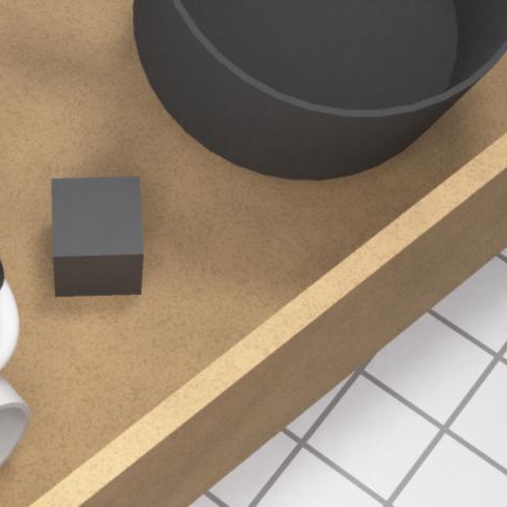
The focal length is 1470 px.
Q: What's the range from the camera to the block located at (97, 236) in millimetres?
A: 674
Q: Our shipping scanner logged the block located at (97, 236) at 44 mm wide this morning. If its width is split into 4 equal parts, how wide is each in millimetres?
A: 11
